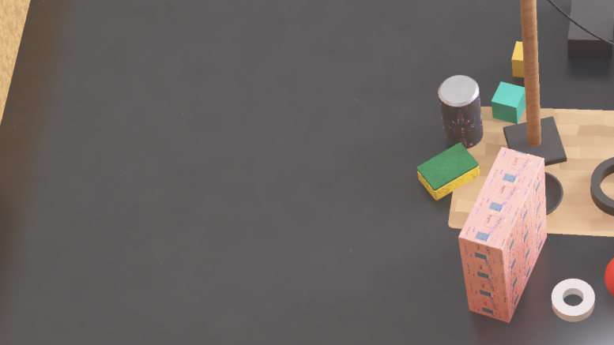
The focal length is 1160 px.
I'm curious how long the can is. 0.4 feet
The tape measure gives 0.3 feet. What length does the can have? 0.3 feet
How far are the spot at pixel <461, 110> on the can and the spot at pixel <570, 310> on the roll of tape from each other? 0.9 feet
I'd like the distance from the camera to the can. 4.4 feet
